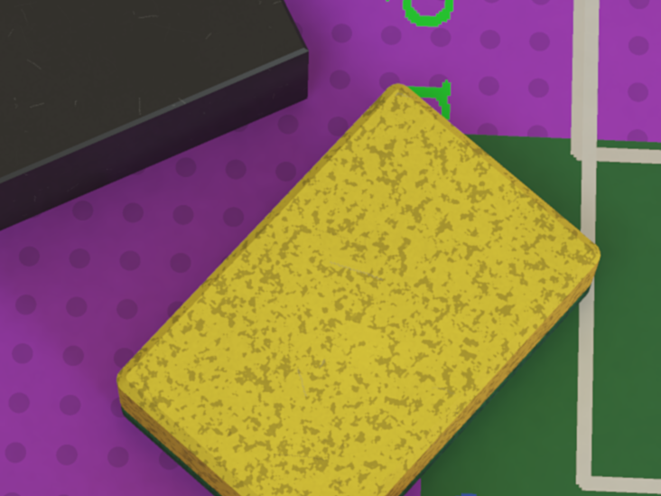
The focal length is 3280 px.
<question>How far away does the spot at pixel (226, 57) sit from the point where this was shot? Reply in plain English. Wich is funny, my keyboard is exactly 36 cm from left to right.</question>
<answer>Along the camera's viewing axis, the spot at pixel (226, 57) is 67.2 cm out.</answer>
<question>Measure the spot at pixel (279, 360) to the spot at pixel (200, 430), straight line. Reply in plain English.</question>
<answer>The segment joining the spot at pixel (279, 360) and the spot at pixel (200, 430) has a length of 2.1 cm.</answer>
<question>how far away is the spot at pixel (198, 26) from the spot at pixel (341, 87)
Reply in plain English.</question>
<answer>From the spot at pixel (341, 87) to the spot at pixel (198, 26) it is 4.3 cm.</answer>
